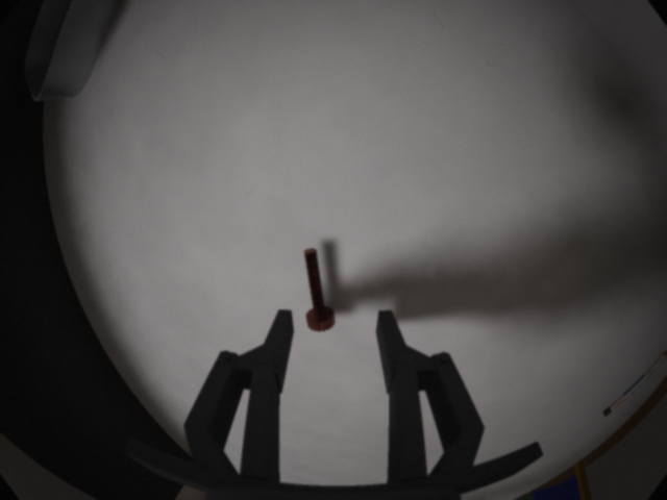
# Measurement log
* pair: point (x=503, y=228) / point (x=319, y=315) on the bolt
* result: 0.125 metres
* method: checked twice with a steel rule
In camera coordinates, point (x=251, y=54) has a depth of 0.113 metres.
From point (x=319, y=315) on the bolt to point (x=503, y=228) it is 0.125 metres.
